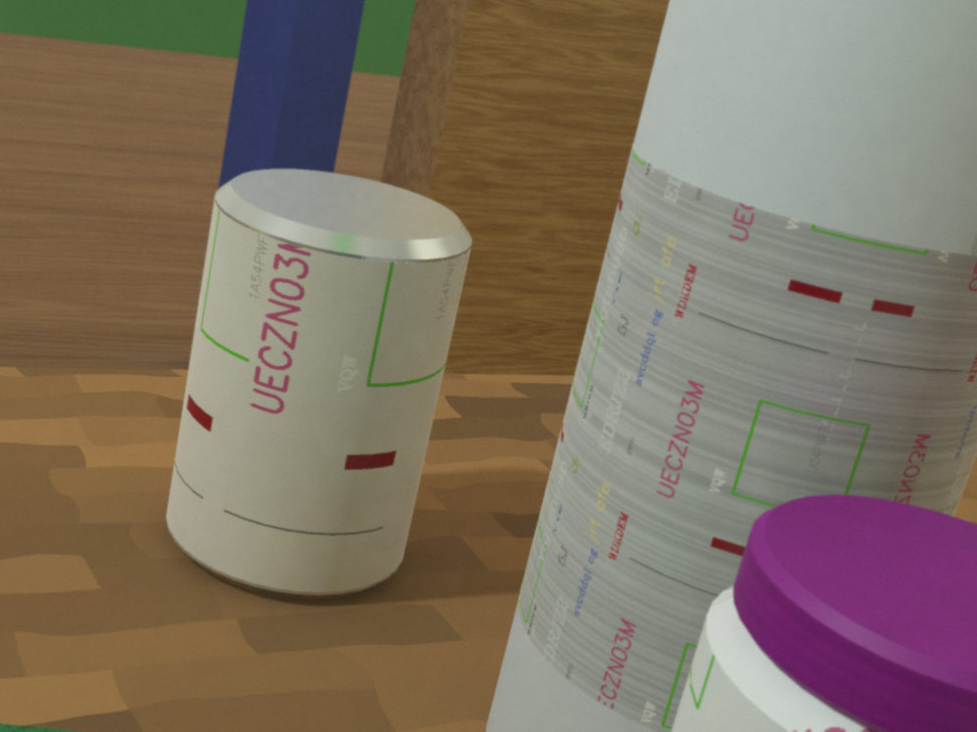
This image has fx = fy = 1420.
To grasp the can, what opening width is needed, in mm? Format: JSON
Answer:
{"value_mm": 71}
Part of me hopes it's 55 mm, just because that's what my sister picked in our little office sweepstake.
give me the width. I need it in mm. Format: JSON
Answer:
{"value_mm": 71}
